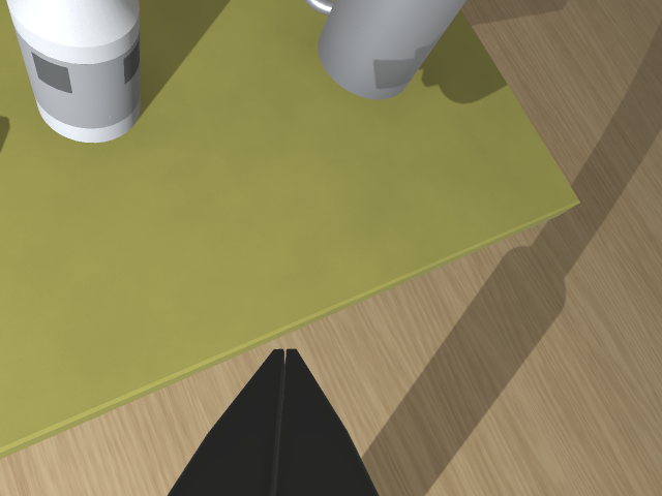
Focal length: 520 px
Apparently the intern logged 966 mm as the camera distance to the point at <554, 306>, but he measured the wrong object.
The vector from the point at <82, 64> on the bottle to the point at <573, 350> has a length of 1147 mm.
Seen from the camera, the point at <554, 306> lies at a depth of 1167 mm.
